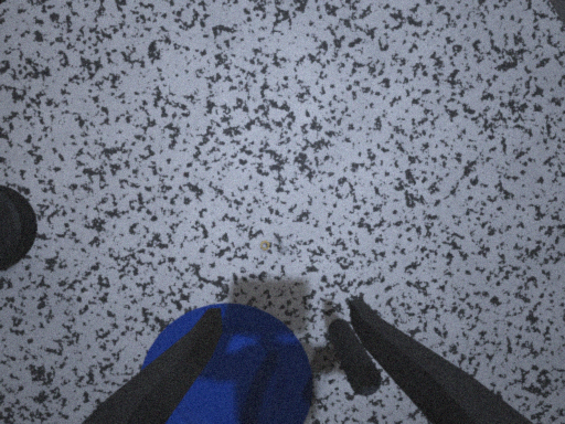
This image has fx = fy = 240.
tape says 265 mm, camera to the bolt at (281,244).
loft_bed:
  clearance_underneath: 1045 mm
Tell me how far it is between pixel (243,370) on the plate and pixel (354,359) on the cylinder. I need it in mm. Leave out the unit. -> 134
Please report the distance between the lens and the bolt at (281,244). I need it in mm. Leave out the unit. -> 265
